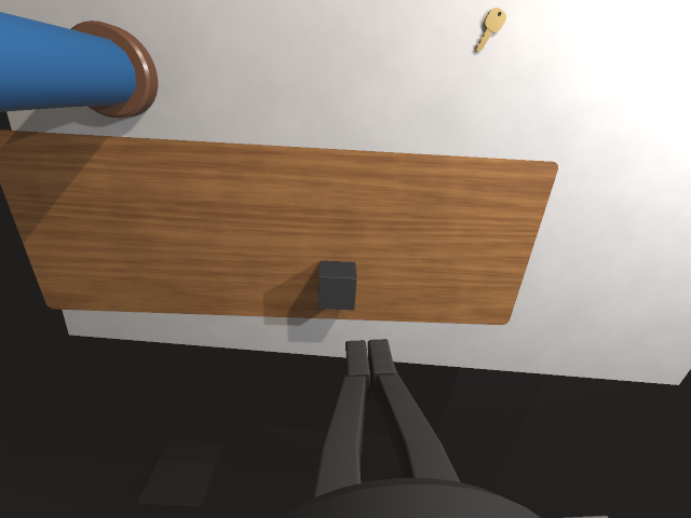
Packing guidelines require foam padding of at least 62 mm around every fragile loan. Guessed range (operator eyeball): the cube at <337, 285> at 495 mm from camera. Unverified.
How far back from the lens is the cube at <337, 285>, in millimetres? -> roughly 435 mm
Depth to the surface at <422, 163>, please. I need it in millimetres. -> roughly 419 mm
